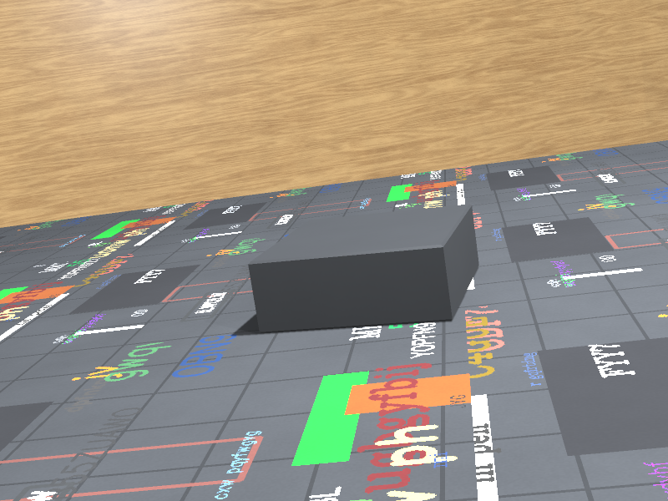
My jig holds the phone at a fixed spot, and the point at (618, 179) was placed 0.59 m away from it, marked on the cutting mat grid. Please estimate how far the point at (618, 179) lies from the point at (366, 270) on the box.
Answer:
~0.29 m
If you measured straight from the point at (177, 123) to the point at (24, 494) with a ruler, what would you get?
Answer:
~2.556 m
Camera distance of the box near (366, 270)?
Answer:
~0.352 m
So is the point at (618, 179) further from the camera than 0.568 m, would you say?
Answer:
yes
